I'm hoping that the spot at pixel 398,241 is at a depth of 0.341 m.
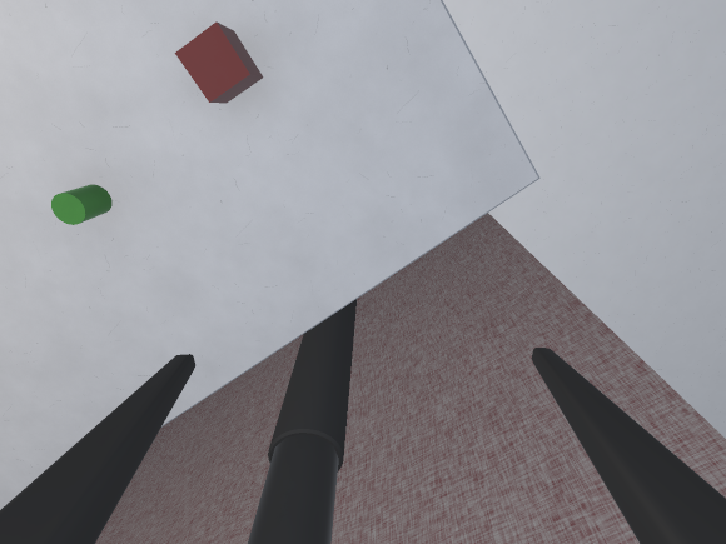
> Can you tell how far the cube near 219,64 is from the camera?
0.286 m
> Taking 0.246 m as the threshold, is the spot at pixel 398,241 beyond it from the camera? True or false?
True
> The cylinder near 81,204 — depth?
0.333 m
